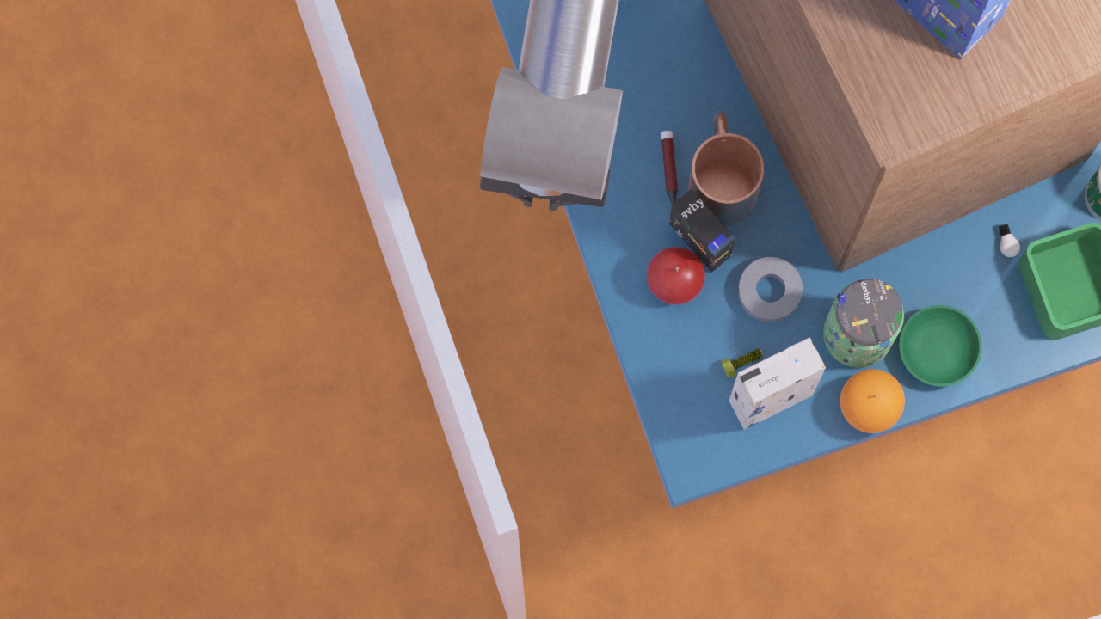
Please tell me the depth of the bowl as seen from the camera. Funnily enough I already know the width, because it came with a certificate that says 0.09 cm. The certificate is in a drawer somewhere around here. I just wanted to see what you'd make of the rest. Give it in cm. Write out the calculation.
0.09 cm can't be right, so I'll go by the picture.
Physical size ≈ 8.8 cm
Opposite edges: (900, 346), (981, 346)
Size in pixels = 981 - 900 = 81 px
Focal length ≈ 3220 px
Depth = focal length · physical size / size in pixels = 3220 · 8.8 / 81 = 349.8 cm
